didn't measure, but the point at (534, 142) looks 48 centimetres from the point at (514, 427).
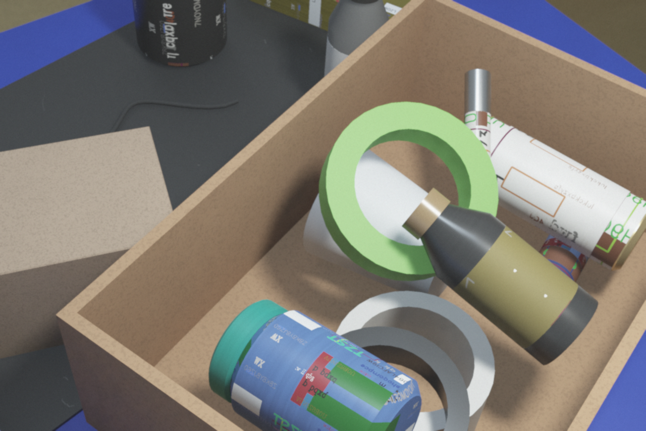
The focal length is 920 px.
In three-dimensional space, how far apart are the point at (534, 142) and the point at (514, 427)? Around 19.6 centimetres, point to point.
